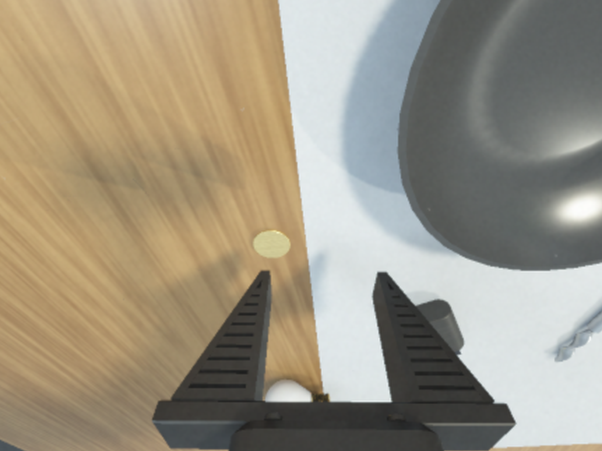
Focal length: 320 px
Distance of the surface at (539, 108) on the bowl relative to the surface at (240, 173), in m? 0.136
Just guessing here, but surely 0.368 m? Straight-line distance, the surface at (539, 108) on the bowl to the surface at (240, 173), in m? 0.136
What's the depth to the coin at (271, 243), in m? 0.188
